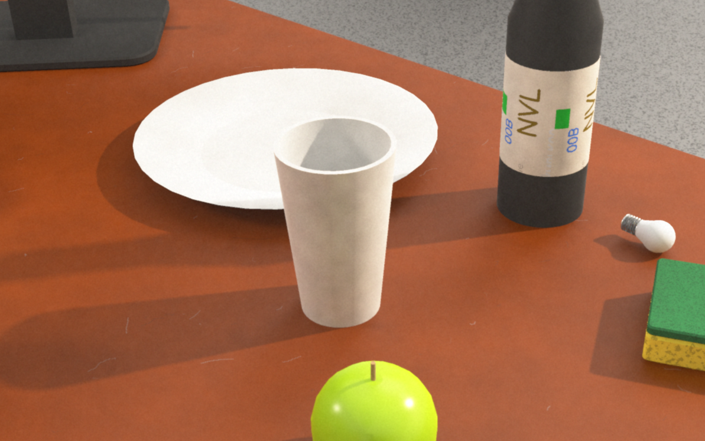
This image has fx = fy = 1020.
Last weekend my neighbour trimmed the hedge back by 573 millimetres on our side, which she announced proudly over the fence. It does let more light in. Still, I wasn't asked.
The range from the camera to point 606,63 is 2722 millimetres.
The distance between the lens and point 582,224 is 700 millimetres.
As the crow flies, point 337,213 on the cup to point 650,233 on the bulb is 223 millimetres.
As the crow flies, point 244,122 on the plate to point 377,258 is 282 millimetres.
